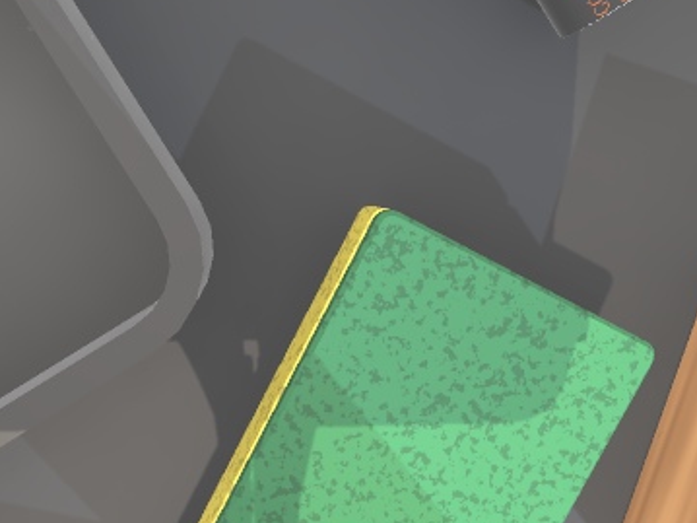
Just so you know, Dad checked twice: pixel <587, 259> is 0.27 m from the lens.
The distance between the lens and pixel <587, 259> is 0.27 m.
